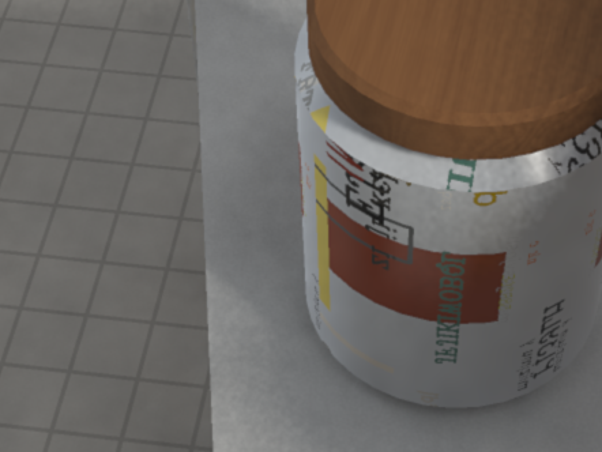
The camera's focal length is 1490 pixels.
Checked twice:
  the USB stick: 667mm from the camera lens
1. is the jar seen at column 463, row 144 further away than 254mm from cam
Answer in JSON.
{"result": true}
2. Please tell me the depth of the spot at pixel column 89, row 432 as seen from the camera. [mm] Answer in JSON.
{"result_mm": 790}
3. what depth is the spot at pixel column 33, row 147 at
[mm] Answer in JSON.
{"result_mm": 919}
